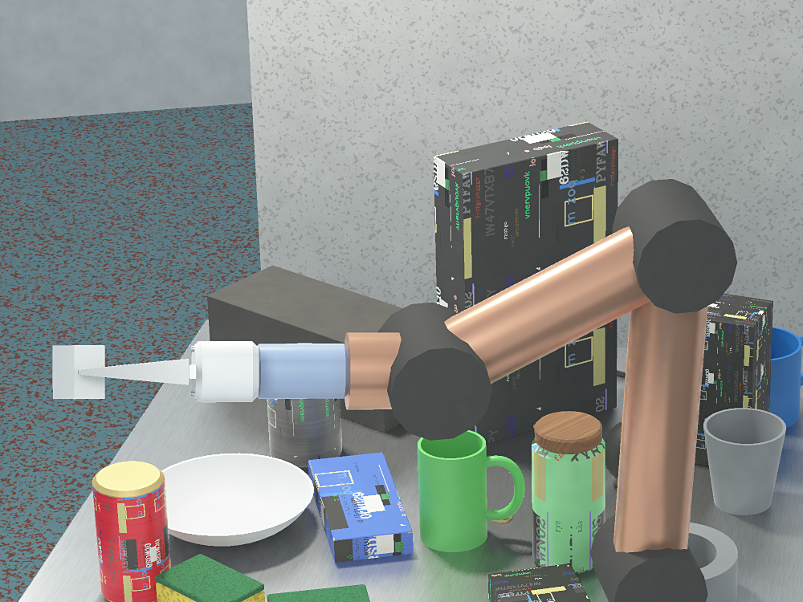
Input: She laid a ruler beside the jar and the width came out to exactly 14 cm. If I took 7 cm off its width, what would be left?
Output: 7 cm.
